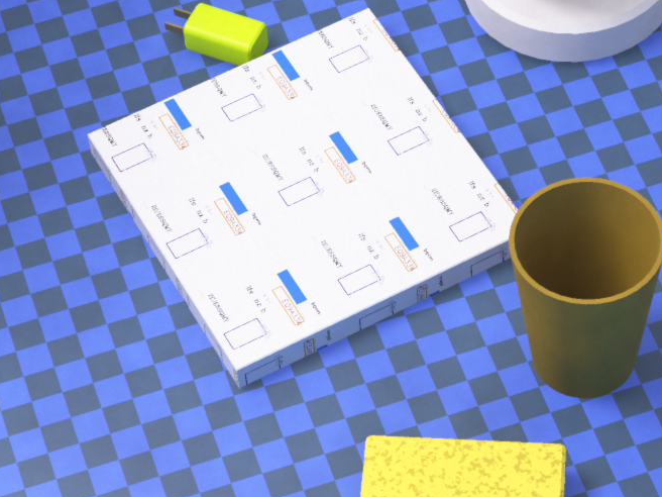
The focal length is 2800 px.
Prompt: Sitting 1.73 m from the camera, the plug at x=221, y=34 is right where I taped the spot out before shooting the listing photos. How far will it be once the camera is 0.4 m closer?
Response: 1.33 m.

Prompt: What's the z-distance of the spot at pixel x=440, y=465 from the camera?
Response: 1.53 m.

